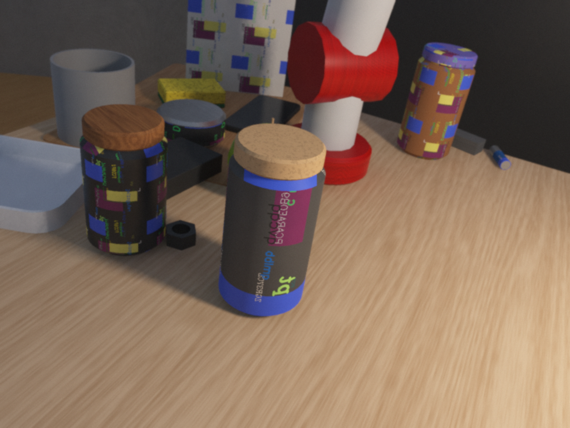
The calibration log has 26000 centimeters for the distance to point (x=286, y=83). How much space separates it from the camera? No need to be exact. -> Roughly 123 centimeters. The 26000 centimeters figure must have the wrong number or unit.
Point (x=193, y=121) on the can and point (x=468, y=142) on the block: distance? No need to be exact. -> approx. 39 centimeters
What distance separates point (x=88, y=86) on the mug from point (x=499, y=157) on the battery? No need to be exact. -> approx. 53 centimeters
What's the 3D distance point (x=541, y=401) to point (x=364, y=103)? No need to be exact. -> approx. 88 centimeters
